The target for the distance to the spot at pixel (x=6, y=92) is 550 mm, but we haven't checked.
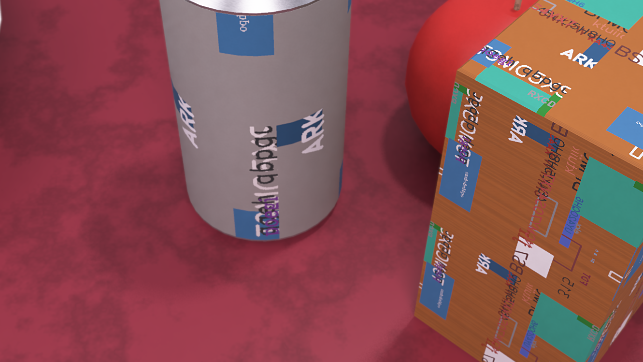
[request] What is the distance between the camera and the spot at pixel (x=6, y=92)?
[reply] 417 mm.
